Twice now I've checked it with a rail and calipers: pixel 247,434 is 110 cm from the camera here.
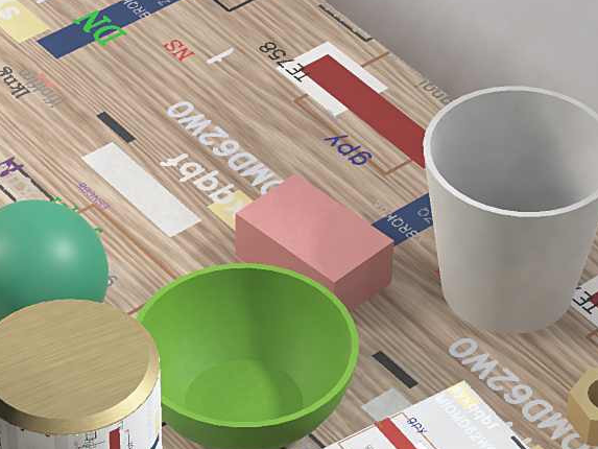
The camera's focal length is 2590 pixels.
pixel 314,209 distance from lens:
121.8 cm
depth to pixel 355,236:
120.5 cm
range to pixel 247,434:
110 cm
